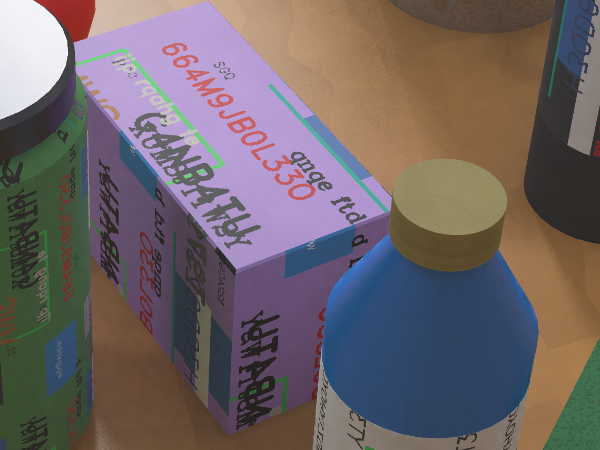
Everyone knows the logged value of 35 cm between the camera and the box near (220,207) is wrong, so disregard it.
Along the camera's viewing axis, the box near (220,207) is 62.2 cm out.
